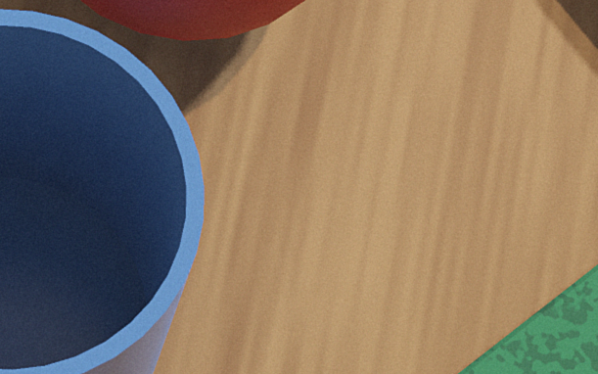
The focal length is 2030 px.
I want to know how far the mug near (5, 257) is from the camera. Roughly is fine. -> Roughly 42 centimetres.
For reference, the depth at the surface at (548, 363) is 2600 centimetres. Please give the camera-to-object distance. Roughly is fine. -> About 40 centimetres, going by the photo. Is 2600 centimetres a typo?
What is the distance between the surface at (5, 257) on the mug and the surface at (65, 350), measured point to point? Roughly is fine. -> Roughly 2 centimetres.
